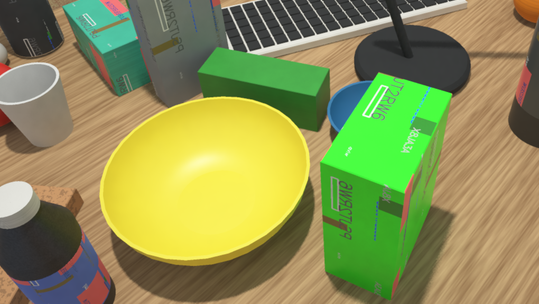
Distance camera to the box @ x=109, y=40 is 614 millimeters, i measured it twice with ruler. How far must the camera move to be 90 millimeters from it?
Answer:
524 millimeters
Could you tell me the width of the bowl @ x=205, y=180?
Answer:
190 millimeters
